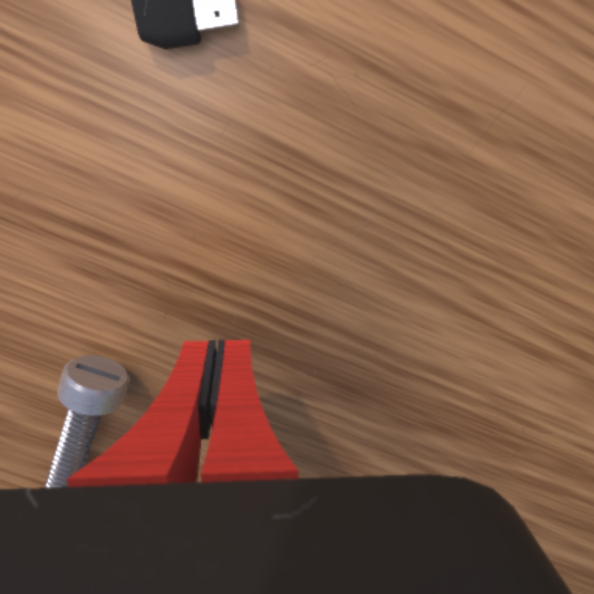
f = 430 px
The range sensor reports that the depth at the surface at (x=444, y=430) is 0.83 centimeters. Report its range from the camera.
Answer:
That 0.83 centimeters doesn't fit this picture. I'd estimate 18 centimeters.
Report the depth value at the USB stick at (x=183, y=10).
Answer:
About 11 centimeters.
